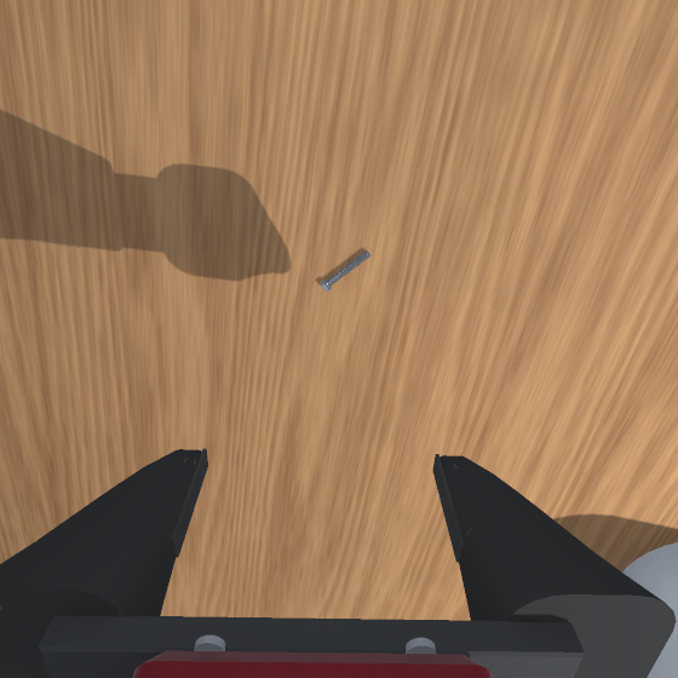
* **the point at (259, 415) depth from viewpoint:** 10 inches
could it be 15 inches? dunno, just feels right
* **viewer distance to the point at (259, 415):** 10 inches
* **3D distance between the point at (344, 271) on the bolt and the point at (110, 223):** 4 inches
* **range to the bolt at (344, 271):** 8 inches
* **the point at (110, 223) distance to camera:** 9 inches
